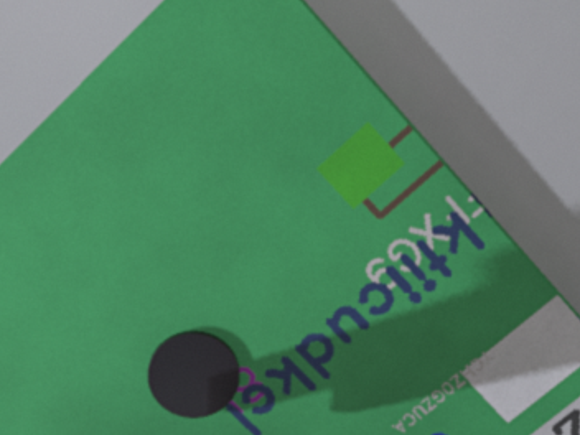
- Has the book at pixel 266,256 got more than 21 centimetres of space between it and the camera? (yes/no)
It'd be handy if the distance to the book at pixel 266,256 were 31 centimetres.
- No
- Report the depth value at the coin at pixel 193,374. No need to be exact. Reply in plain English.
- Approximately 14 centimetres.
